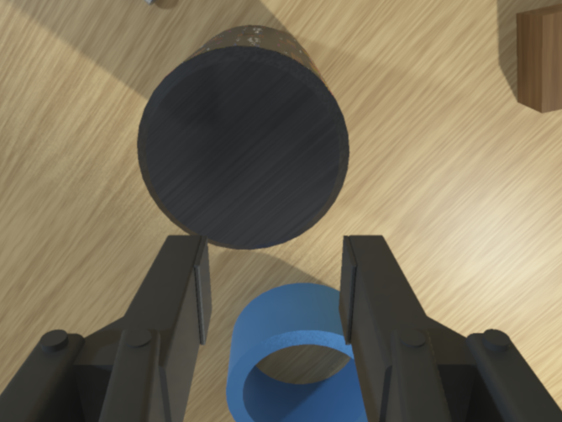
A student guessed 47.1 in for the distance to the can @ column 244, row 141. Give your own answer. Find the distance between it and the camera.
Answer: About 6.4 in
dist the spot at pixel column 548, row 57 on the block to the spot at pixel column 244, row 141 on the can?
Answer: About 6.5 in
